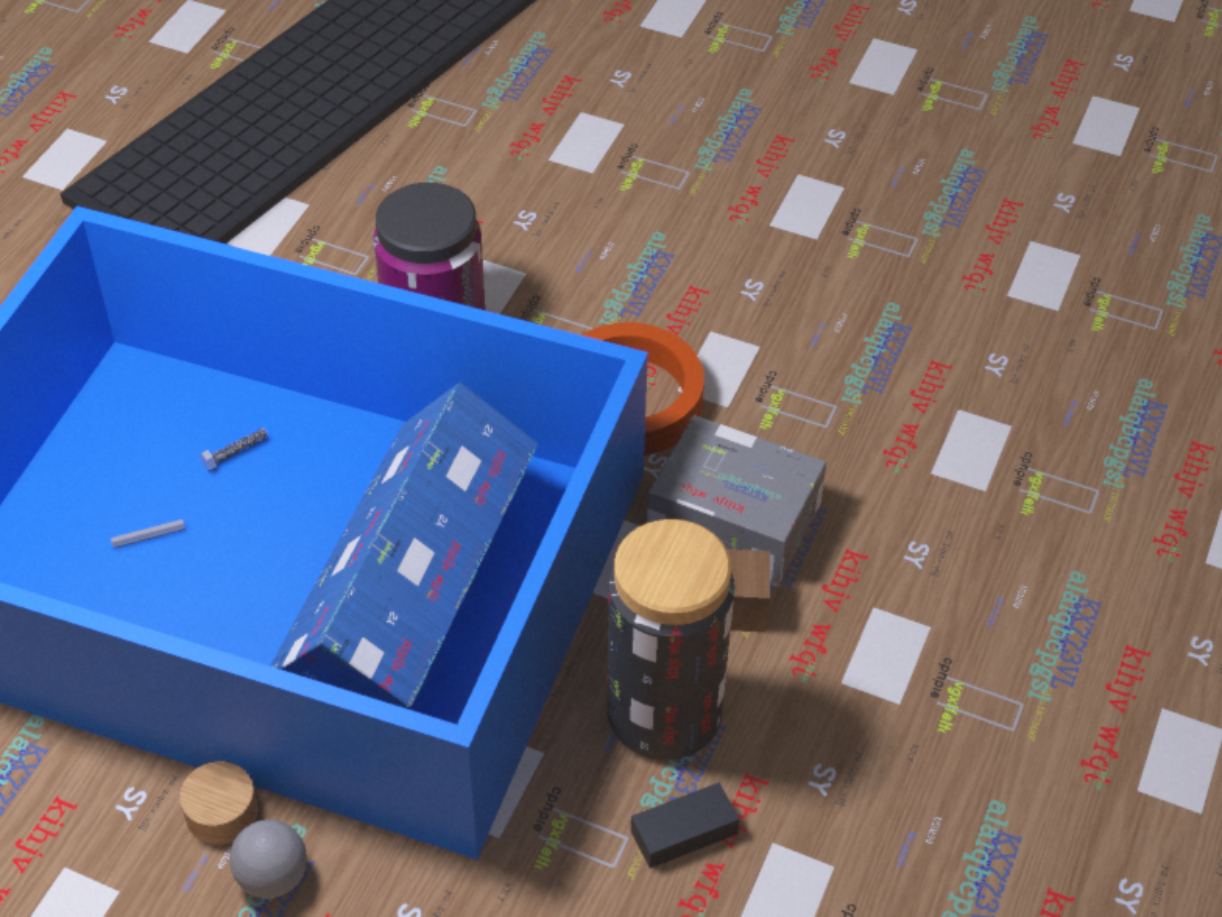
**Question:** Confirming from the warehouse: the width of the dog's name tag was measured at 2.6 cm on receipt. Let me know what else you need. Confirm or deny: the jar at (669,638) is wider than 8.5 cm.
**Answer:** No.

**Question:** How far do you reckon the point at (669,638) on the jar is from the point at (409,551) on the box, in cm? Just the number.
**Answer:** 18

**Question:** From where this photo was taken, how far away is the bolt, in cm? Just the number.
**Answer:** 131.1

